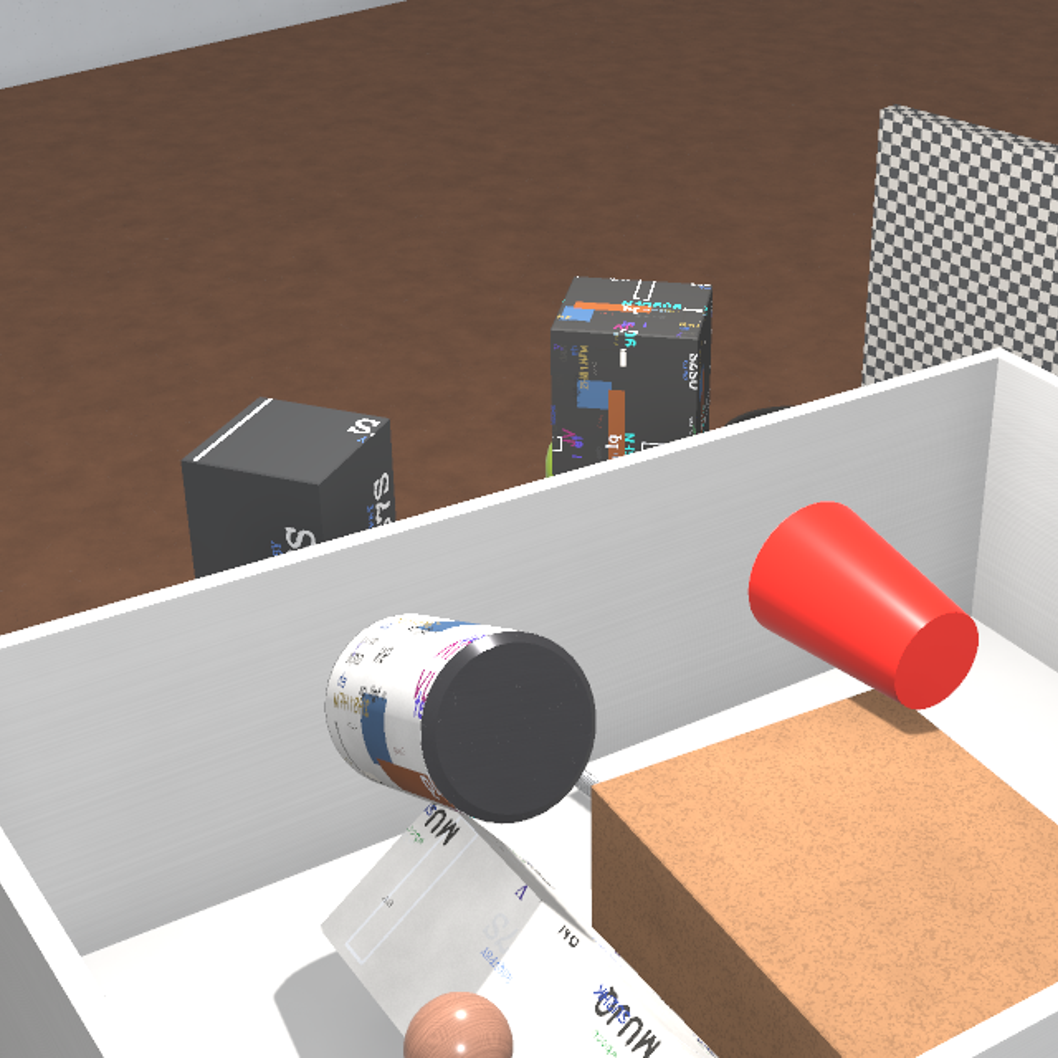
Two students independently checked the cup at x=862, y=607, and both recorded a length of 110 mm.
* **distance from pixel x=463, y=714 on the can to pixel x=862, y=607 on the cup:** 217 mm
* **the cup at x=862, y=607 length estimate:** 110 mm
